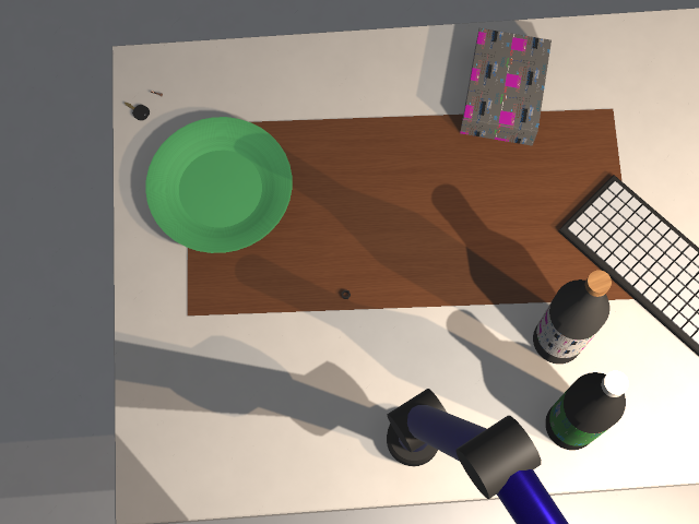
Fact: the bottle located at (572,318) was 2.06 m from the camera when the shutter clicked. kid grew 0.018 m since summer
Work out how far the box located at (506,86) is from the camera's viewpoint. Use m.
2.44

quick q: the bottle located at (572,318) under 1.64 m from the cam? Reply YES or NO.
NO

